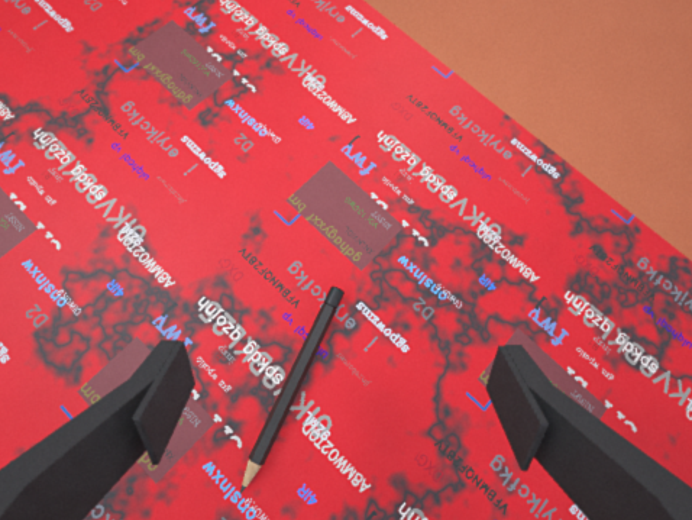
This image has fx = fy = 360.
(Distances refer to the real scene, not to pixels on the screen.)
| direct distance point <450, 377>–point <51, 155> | 32cm |
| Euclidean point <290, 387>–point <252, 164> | 16cm |
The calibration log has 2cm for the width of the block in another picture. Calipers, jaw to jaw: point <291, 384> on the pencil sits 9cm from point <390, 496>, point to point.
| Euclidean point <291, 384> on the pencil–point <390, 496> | 9cm |
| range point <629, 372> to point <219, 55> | 38cm |
